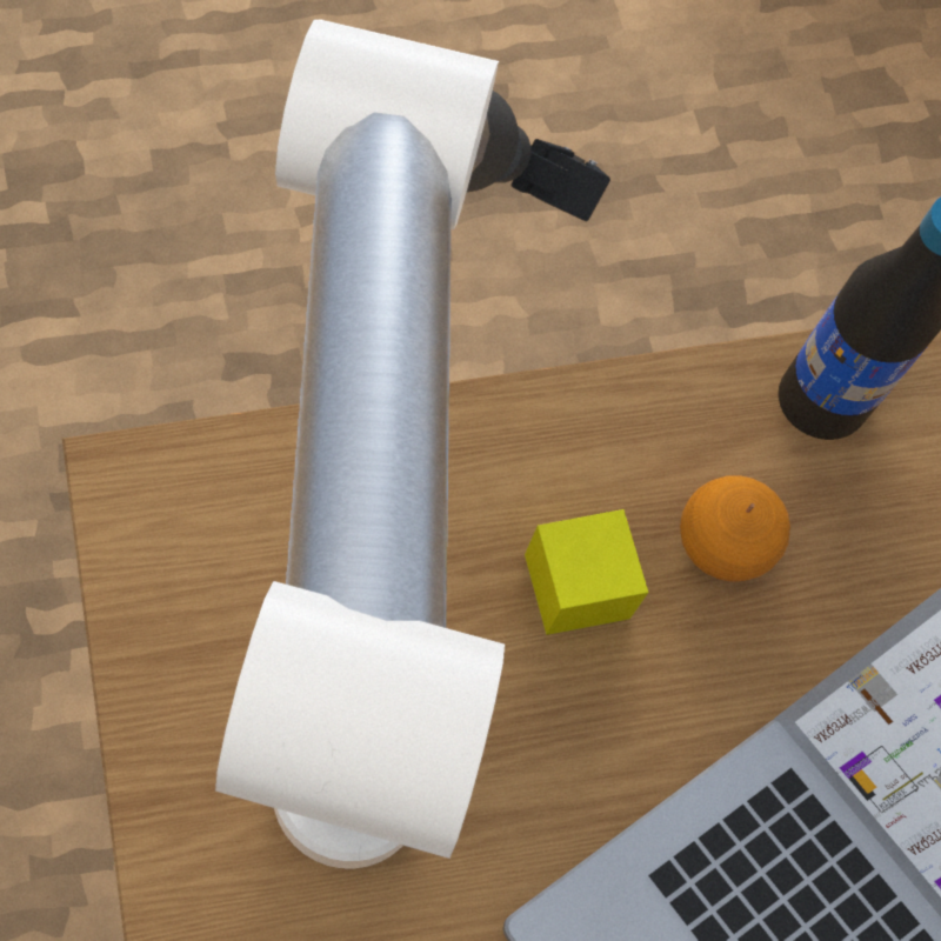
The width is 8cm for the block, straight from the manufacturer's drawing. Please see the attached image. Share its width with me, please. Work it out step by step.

True span ≈ 8.0 cm (given)
Answer: 8.0 cm
